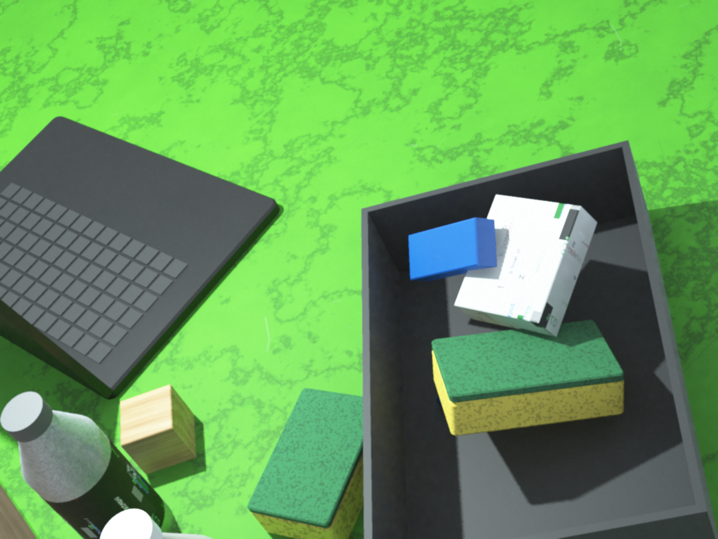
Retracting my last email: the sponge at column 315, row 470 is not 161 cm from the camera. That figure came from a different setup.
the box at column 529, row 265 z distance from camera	86 cm
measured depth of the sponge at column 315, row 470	87 cm
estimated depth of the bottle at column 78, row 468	84 cm
